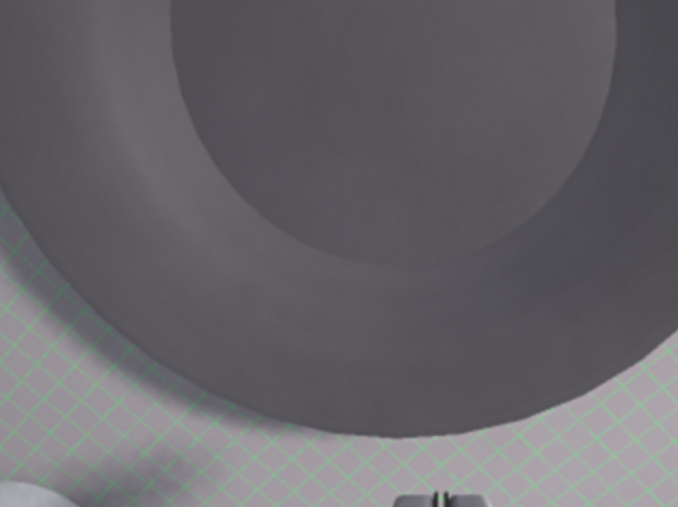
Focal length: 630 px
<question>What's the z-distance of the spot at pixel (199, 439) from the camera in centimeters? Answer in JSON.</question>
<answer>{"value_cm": 20.1}</answer>
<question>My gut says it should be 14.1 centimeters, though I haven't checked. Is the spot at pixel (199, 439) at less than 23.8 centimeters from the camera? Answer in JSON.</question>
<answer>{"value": true}</answer>
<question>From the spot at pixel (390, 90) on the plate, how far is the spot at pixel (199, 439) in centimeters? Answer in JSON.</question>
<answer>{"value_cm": 12}</answer>
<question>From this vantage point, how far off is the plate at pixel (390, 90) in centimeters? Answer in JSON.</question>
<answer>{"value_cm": 16.1}</answer>
